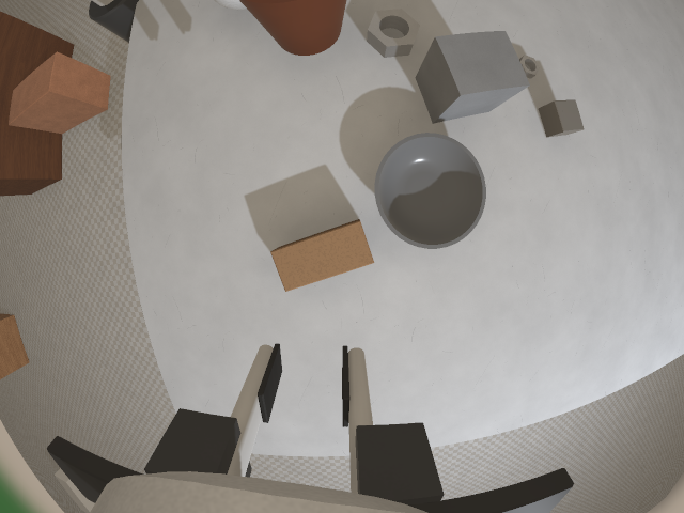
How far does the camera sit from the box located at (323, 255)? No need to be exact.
about 21cm
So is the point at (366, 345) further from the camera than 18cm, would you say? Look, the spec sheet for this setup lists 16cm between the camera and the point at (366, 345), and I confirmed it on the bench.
no
